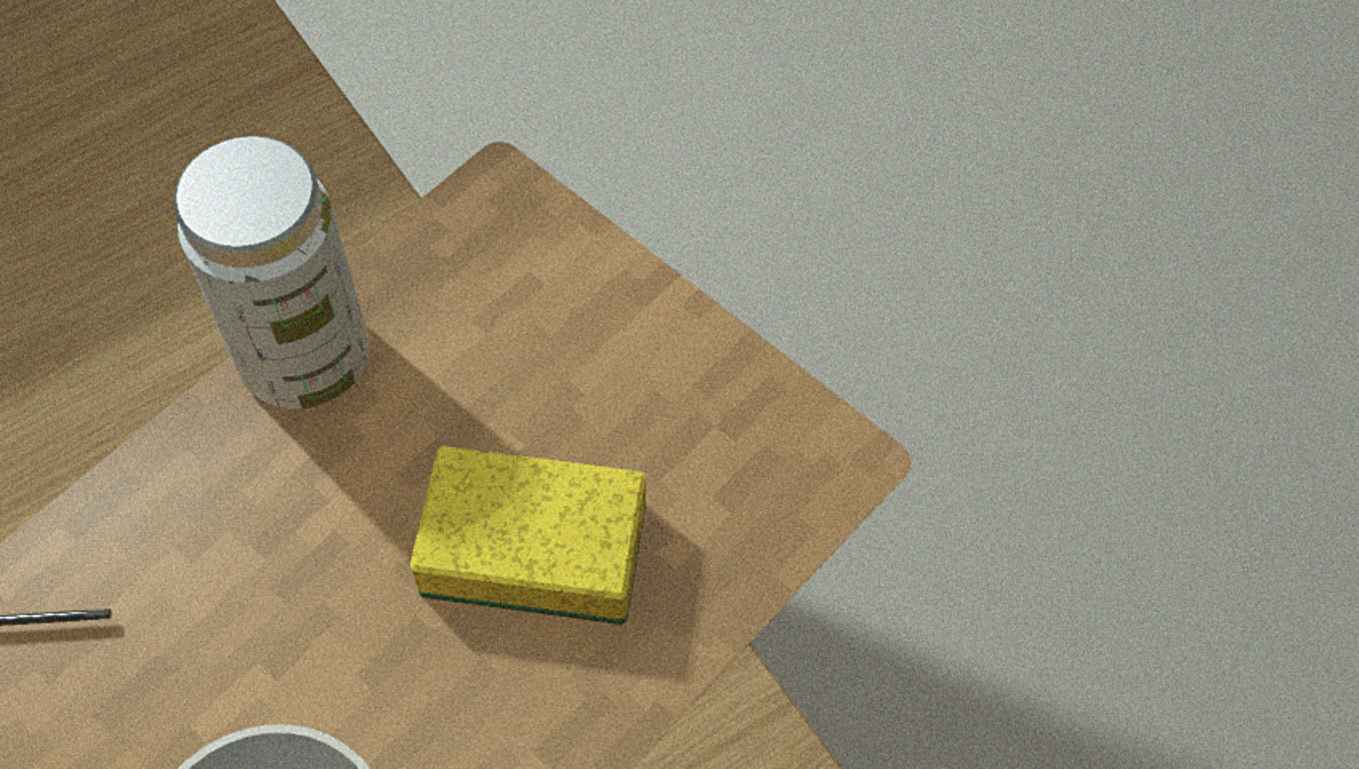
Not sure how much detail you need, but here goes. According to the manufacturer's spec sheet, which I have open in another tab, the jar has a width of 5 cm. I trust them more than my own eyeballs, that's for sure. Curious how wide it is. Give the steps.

Physical span = 5.0 cm (given)
There's nothing to calculate: the width is 5.0 cm.
